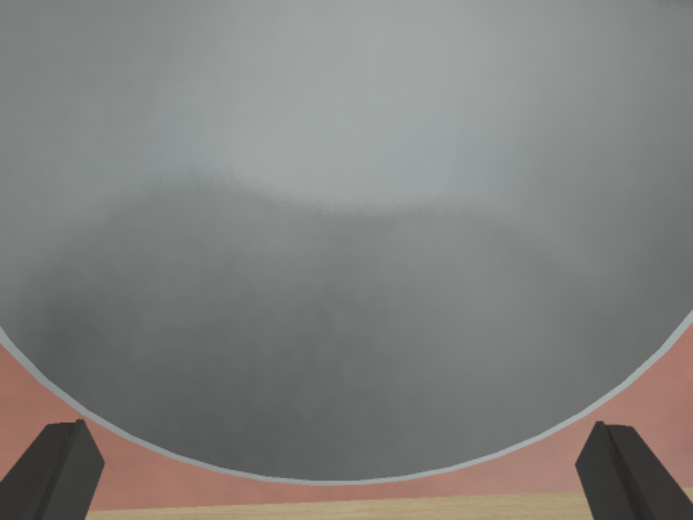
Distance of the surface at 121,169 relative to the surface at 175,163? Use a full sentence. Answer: The straight-line distance between the surface at 175,163 and the surface at 121,169 is 1.9 cm.
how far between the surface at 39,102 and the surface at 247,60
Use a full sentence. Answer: The straight-line distance between the surface at 39,102 and the surface at 247,60 is 6.1 cm.
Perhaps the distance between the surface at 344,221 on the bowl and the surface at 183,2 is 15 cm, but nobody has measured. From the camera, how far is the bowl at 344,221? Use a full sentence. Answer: The camera is separated from the bowl at 344,221 by 21.3 cm.
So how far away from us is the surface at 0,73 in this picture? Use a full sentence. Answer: Relative to the camera, the surface at 0,73 sits at a depth of 12 cm.
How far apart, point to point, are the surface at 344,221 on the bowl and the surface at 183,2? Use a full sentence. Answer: A straight line from the surface at 344,221 on the bowl to the surface at 183,2 would be 9.4 cm long.
